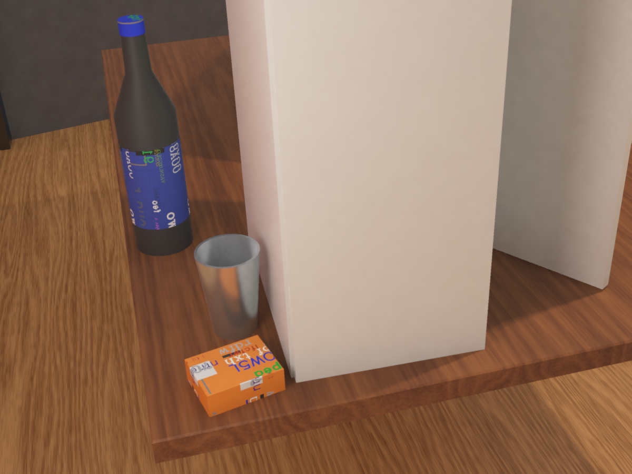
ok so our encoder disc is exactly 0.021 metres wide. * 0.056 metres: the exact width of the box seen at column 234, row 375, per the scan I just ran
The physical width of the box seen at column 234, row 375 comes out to 0.056 metres.
